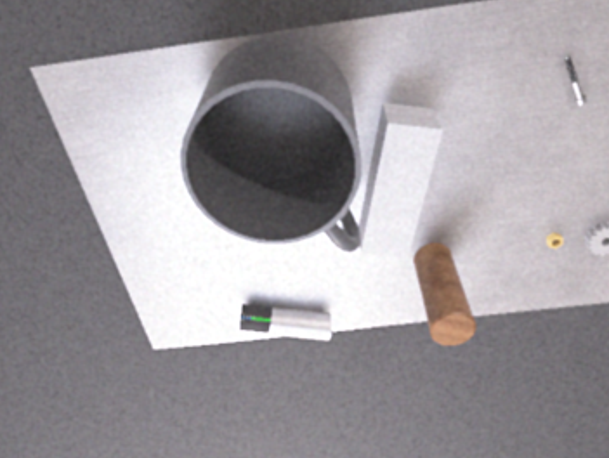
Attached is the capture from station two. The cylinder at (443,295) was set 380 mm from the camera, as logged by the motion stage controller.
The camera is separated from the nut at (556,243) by 430 mm.
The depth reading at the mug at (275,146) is 386 mm.
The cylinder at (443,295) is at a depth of 380 mm.
